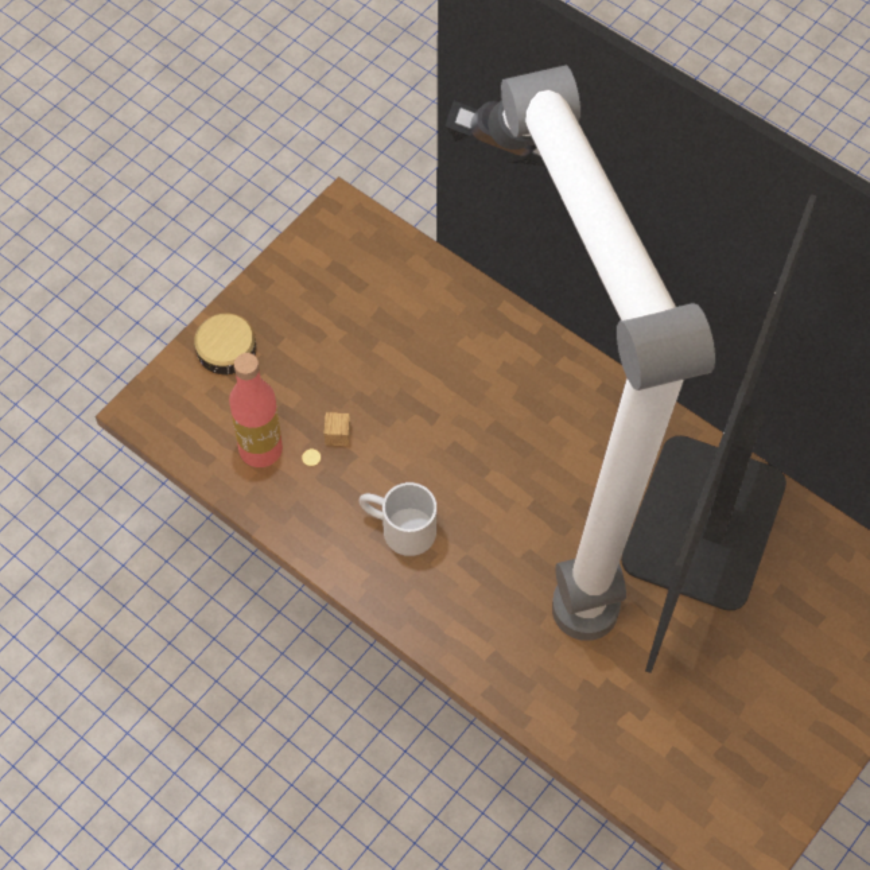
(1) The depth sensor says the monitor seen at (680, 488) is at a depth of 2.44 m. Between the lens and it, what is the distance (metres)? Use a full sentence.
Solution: The z-distance from the camera to the monitor seen at (680, 488) is 2.44 m.
